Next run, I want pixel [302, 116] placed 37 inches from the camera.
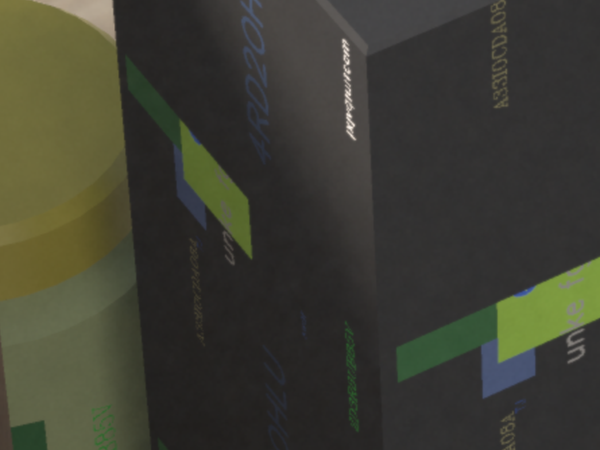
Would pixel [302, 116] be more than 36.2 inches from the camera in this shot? No.
